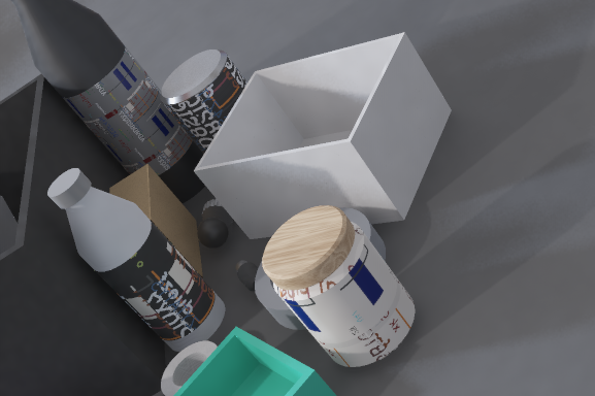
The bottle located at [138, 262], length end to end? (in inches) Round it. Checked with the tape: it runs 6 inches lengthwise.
From what you told me, 6 inches.

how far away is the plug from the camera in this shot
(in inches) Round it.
Depth: 28 inches.

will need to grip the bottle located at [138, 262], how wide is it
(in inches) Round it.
2 inches

